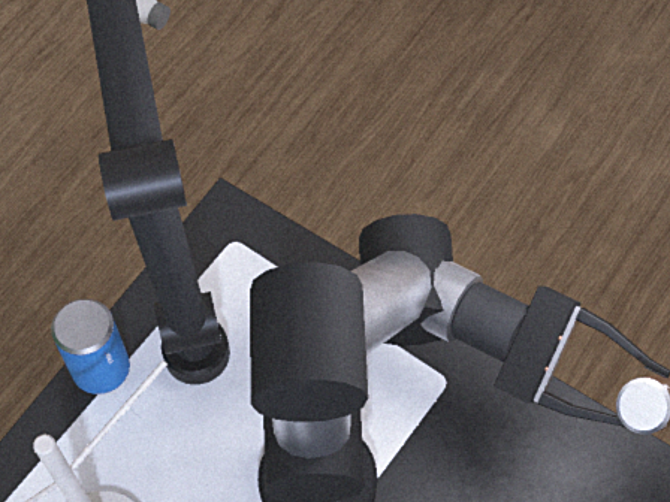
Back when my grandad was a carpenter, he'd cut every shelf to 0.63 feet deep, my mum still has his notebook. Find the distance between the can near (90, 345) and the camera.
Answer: Looks like 5 feet.
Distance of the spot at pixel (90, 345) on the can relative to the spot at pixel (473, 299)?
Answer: Straight line: 1.3 feet.
